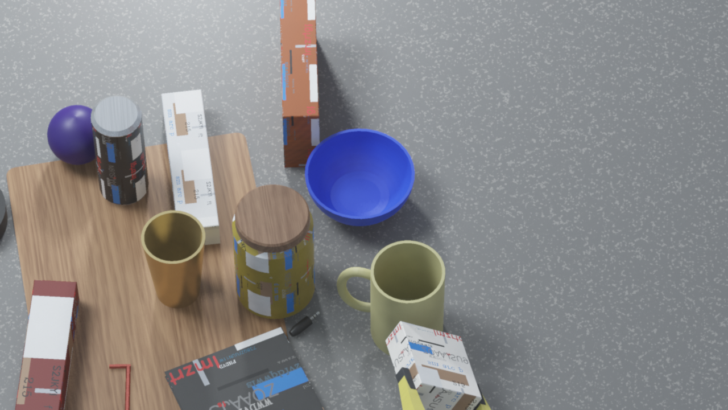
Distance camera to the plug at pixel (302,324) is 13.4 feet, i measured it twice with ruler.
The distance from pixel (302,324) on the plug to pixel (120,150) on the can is 1.1 feet.
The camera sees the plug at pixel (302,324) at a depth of 13.4 feet.
